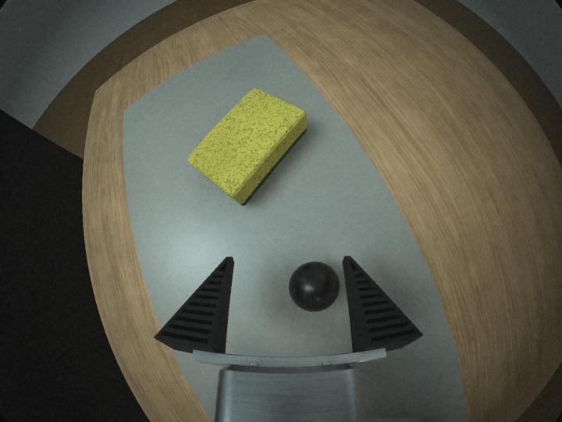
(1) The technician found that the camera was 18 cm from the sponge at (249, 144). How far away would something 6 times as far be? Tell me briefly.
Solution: Going by the figure you gave, it's 108 cm.
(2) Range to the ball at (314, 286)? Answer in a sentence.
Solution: The camera sees the ball at (314, 286) at a depth of 14 cm.
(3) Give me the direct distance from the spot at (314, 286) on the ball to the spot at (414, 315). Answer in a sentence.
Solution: Taking depth into account, the spot at (314, 286) on the ball and the spot at (414, 315) are 11.3 cm apart.
